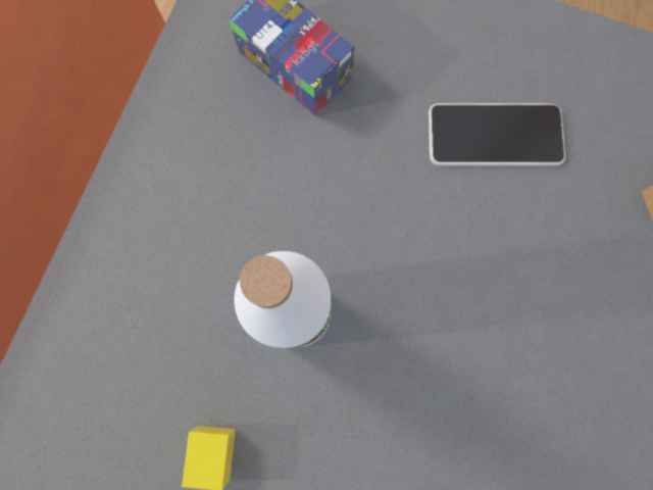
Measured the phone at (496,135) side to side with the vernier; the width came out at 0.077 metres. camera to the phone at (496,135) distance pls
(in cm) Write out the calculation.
Real size ≈ 7.7 cm (your figure)
Opposite edges: (496, 104), (496, 165)
Size in the image = 165 - 104 = 61 px
Focal length ≈ 530 px
Depth = focal length · real size / size in the image = 530 · 7.7 / 61 = 66.9 cm
